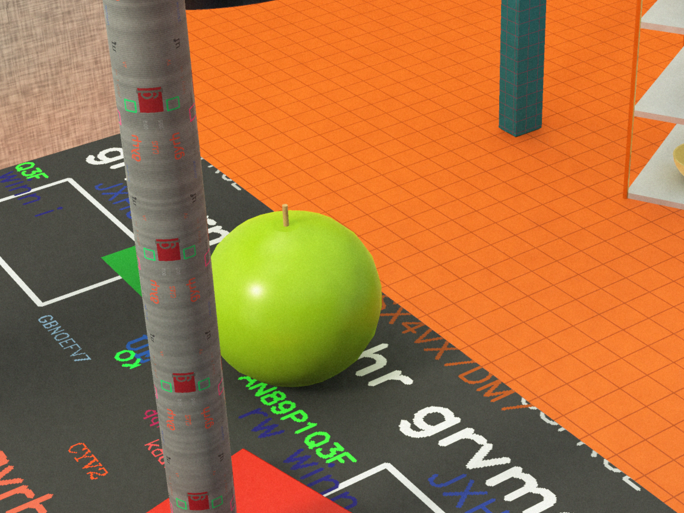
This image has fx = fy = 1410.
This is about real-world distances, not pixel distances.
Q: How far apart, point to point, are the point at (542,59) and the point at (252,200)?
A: Estimated: 163.2 centimetres.
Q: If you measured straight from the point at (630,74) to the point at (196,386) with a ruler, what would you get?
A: It's about 226.6 centimetres.
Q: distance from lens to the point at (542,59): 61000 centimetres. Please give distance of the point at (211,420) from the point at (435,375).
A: It's about 19.8 centimetres.
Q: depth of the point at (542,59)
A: That 61000 centimetres doesn't fit this picture. I'd estimate 237 centimetres.
